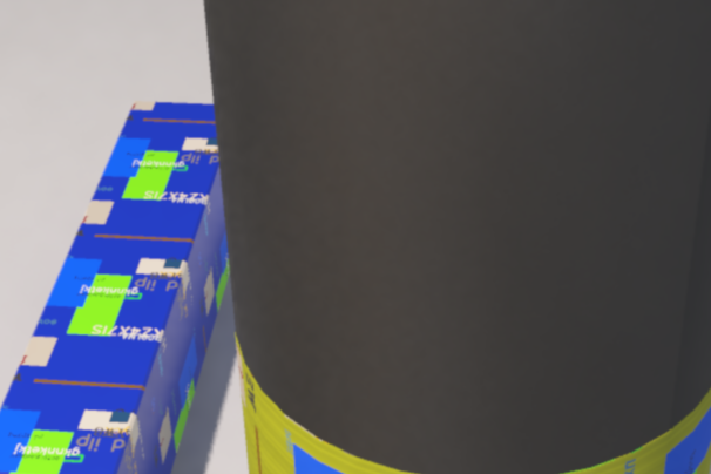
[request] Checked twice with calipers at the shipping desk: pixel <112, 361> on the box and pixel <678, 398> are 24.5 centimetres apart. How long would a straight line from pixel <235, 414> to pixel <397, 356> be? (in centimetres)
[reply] It comes to 28.6 centimeters.
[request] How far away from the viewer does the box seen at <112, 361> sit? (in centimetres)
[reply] 48.1 centimeters from the camera.
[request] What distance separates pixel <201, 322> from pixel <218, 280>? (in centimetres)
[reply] It comes to 3.1 centimeters.
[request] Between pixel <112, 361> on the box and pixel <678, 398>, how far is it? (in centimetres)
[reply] The stated value is 24.5 centimeters.
